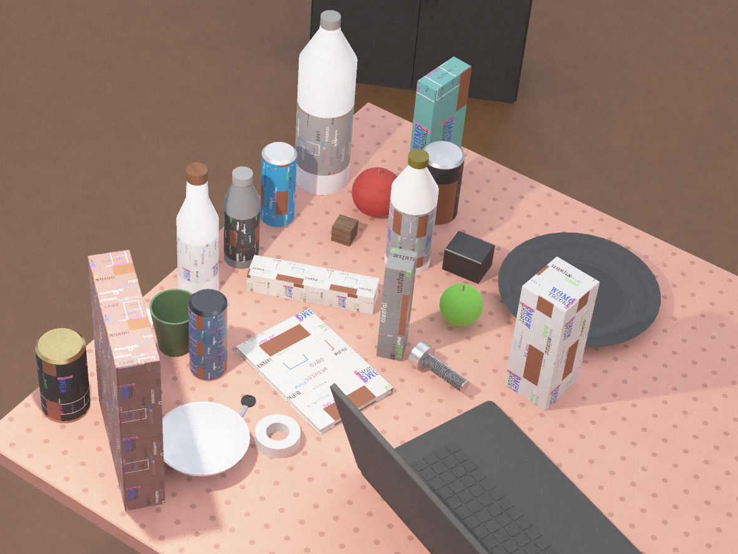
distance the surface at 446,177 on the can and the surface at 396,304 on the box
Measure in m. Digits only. 0.3
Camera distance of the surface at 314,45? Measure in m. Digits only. 2.41
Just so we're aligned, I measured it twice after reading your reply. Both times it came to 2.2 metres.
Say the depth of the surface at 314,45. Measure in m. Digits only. 2.2
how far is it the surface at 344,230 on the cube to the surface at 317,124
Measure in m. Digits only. 0.15
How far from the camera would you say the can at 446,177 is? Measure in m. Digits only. 2.25
